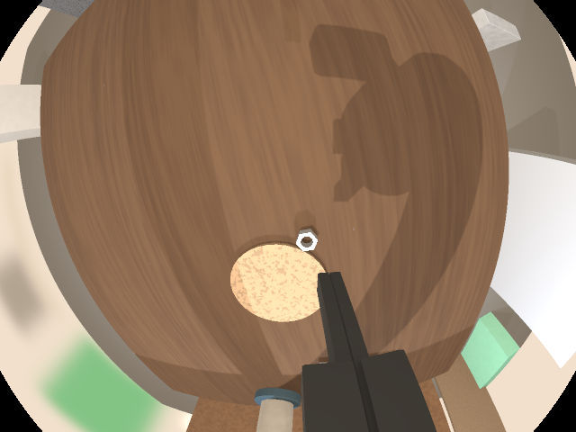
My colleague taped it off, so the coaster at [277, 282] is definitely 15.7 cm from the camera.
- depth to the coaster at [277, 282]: 15.7 cm
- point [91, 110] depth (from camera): 12.1 cm
